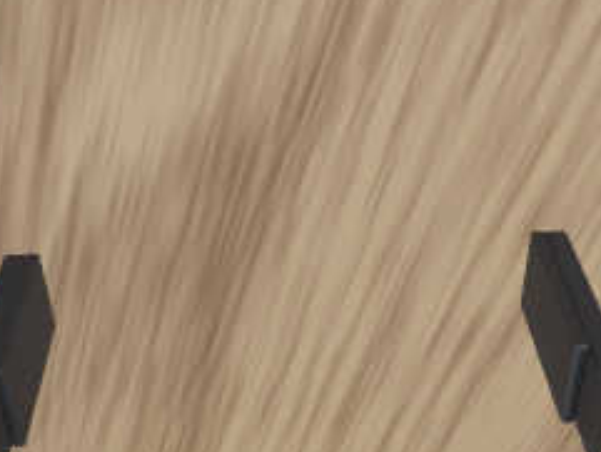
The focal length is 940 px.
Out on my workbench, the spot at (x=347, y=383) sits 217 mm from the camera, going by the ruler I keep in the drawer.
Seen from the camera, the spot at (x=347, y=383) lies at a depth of 217 mm.
